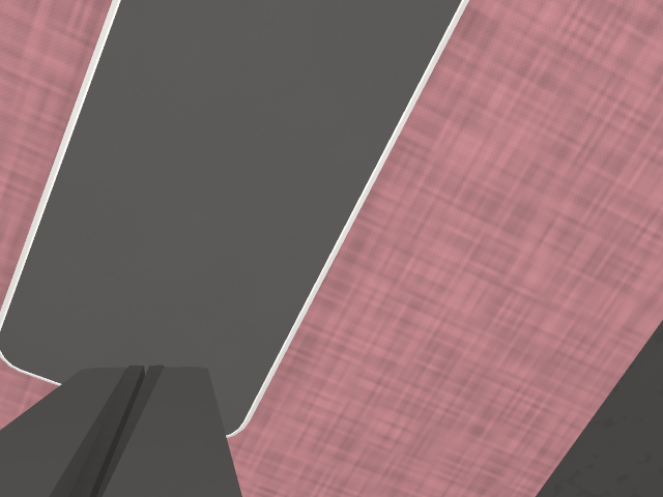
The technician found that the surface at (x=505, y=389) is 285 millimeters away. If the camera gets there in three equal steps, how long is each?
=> 95 millimeters.
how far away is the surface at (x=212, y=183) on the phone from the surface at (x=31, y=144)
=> 65 millimeters.
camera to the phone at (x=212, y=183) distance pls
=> 231 millimeters.
